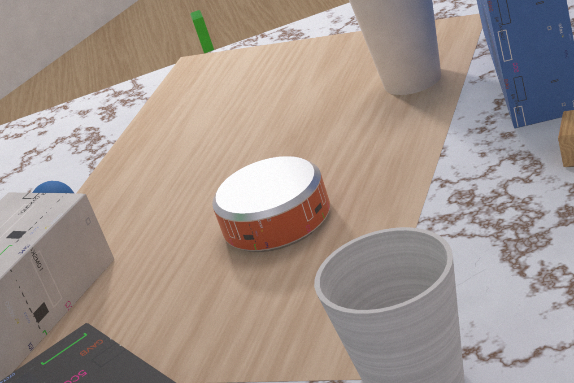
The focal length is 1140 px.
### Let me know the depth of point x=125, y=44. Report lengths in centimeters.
380.6 cm.

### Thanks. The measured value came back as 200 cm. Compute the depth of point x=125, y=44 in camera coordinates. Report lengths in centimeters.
200 cm.

